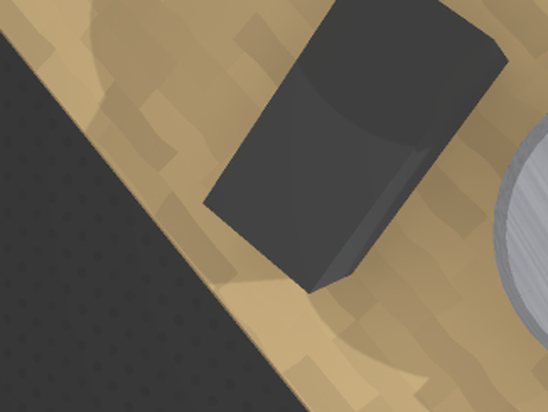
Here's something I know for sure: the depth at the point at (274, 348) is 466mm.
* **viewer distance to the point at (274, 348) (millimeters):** 466
